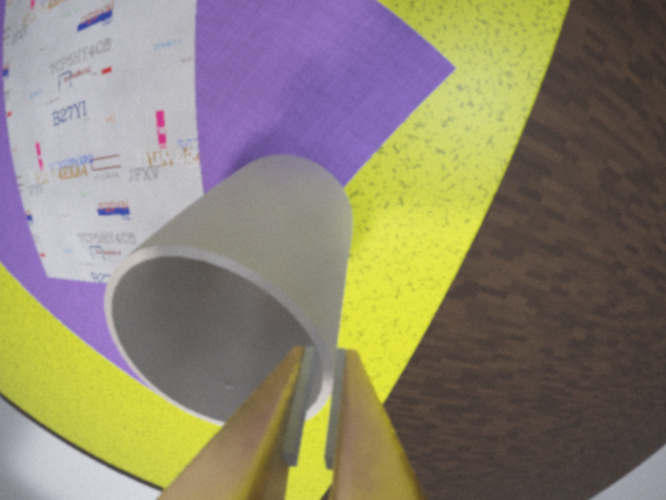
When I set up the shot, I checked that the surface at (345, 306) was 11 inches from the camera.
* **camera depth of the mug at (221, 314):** 8 inches
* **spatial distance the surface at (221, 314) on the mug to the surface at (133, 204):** 6 inches
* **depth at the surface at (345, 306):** 11 inches
